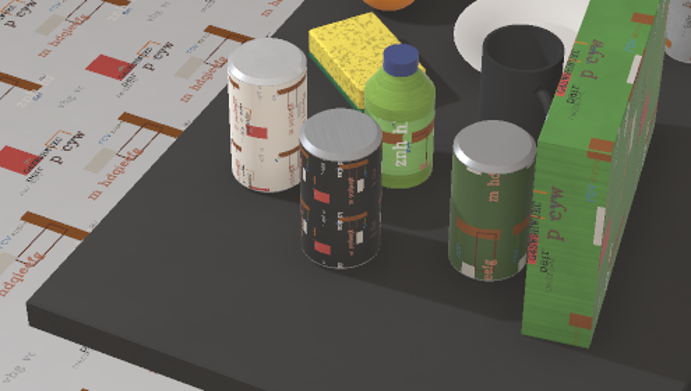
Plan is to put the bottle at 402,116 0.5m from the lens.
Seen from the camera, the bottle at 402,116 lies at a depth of 1.6m.
